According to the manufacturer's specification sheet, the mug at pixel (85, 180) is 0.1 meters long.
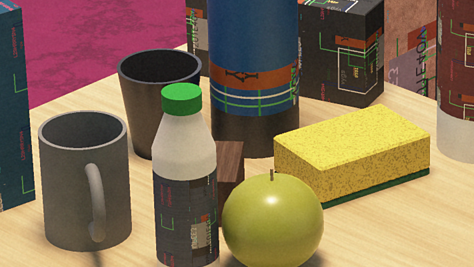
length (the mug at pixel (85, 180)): 0.1 meters.
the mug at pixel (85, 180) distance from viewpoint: 1.4 meters.
